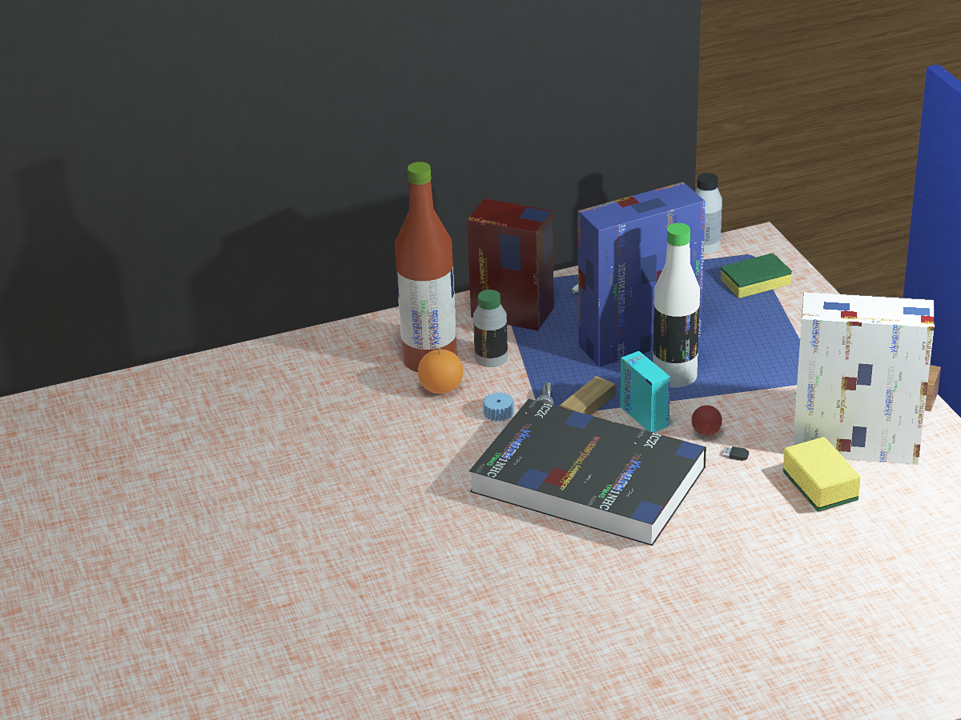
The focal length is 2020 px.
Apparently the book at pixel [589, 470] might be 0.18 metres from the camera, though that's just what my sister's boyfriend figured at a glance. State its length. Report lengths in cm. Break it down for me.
Distance ≈ 253.3 cm
Endpoints: (493, 441), (684, 497)
Apparent size = √((684 - 493)² + (497 - 441)²) = 199 px
True size = distance · apparent size / focal length = 253.3 · 199 / 2020 = 25.0 cm
